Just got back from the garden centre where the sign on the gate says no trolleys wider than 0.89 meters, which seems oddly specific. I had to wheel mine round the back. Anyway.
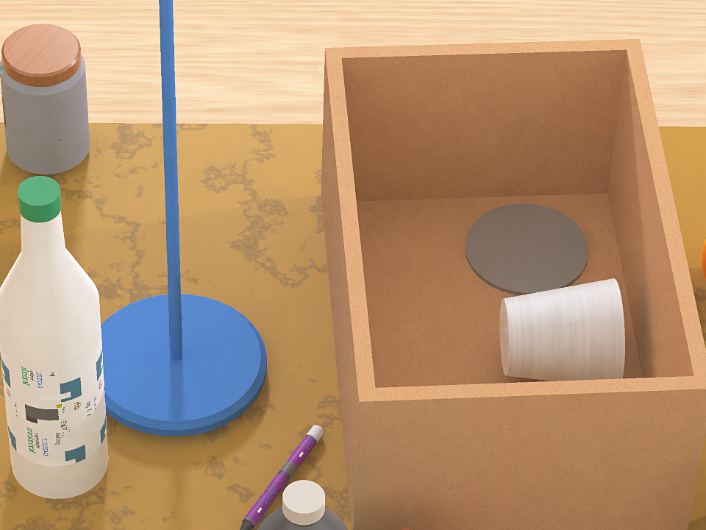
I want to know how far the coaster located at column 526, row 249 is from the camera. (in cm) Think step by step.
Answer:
Actual size ≈ 10.5 cm
Edge pixels: (467, 258), (585, 237)
Size in pixels = √((585 - 467)² + (258 - 237)²) = 120 px
Focal length ≈ 2780 px
Depth = focal length · actual size / size in pixels = 2780 · 10.5 / 120 = 243.2 cm
